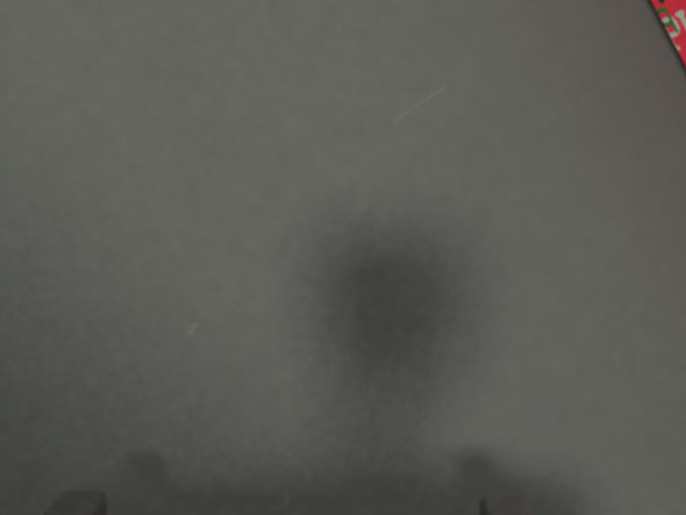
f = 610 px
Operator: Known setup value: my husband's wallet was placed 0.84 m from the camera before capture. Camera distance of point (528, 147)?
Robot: ~0.146 m
